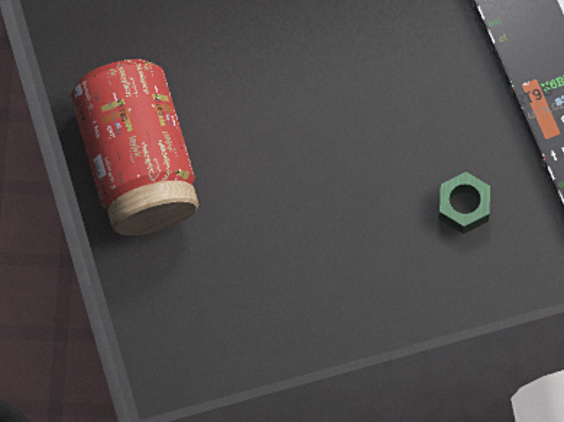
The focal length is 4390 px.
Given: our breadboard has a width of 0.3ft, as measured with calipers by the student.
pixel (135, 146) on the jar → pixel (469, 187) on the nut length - 0.7ft
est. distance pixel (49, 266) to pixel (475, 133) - 1ft
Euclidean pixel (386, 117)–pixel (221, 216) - 0.4ft
